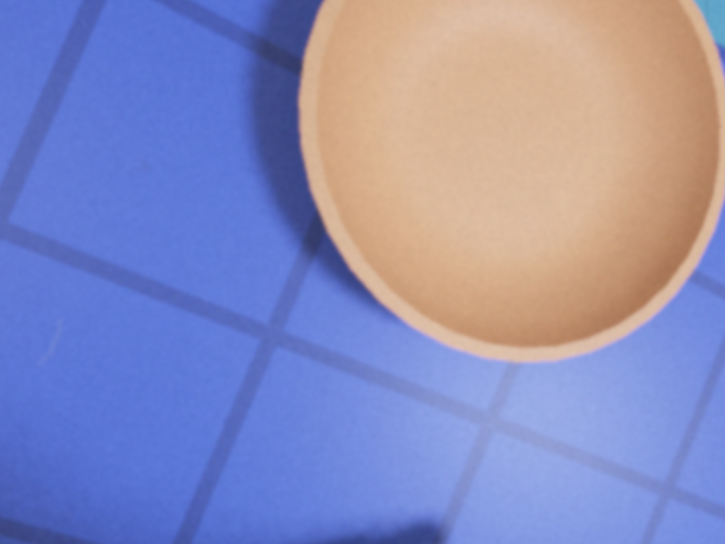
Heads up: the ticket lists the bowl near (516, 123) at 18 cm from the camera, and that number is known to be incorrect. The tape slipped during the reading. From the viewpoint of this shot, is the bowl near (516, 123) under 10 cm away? Nope
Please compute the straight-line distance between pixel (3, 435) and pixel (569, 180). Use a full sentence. A straight line from pixel (3, 435) to pixel (569, 180) would be 13 cm long.
